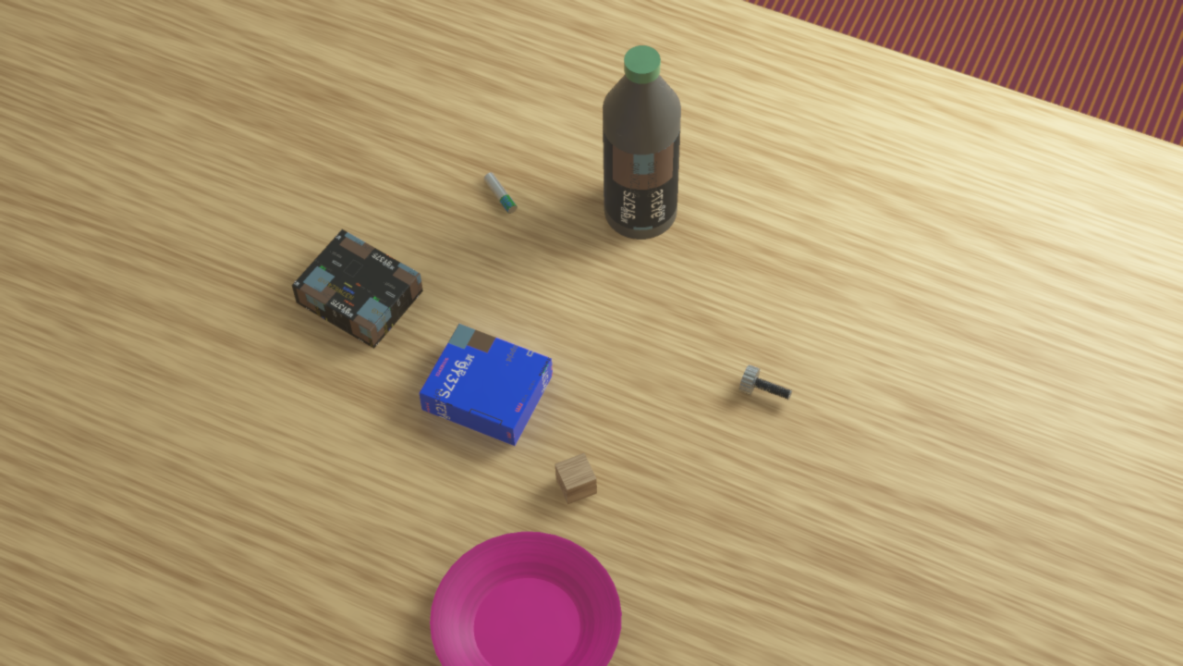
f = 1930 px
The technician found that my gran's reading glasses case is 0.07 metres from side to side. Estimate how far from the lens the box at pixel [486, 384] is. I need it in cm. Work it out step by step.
Real size: about 9.3 cm
Edge pixels: (435, 364), (537, 403)
Size in the image = sqrt((537 - 435)^2 + (403 - 364)^2) = 109 px
Depth = focal length * real size / size in the image = 1930 * 9.3 / 109 = 164.7 cm
